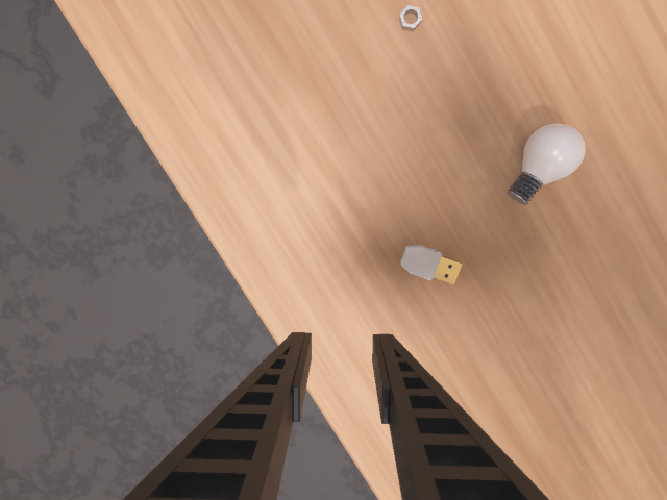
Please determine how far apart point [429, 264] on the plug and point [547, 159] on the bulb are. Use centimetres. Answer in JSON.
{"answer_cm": 7.3}
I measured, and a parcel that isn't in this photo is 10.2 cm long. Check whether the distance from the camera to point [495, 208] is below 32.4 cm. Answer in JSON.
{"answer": true}
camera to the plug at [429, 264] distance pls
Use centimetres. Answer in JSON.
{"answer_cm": 22}
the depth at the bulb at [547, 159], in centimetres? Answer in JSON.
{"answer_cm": 19.5}
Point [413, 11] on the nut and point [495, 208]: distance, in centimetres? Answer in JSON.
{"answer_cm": 10.6}
